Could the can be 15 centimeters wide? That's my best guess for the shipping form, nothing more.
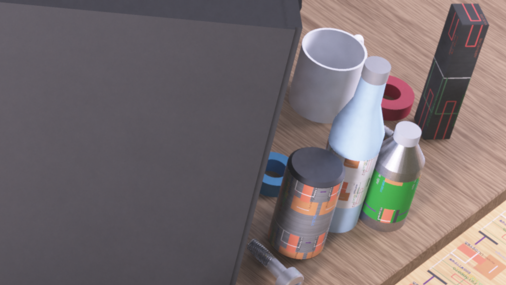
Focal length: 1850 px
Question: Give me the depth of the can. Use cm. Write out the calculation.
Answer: True span ≈ 6.5 cm
Endpoints: (277, 195), (334, 210)
Span in pixels = √((334 - 277)² + (210 - 195)²) = 59 px
Distance from the camera = focal length × true span / span in pixels = 1850 × 6.5 / 59 = 203.8 cm
